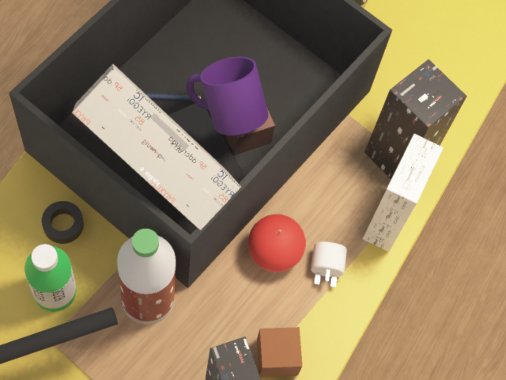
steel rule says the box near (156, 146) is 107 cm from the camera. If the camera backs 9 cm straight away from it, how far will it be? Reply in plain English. That would be 116 cm.
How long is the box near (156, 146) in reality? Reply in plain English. The span of the box near (156, 146) along its longest direction is 18 cm.
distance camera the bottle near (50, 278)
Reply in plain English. The depth at the bottle near (50, 278) is 111 cm.
